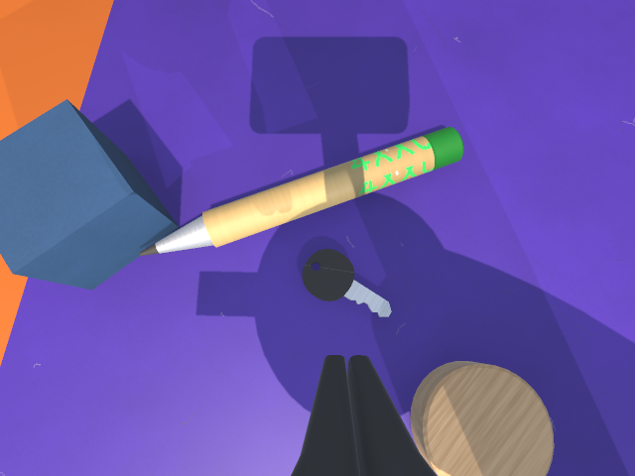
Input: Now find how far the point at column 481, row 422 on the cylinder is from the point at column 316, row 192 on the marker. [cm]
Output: 10.3 cm
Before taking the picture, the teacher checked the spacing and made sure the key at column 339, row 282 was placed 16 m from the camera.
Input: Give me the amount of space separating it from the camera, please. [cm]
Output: 16 m can't be right. It looks like about 16.2 cm.
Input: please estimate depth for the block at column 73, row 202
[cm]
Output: 12.7 cm
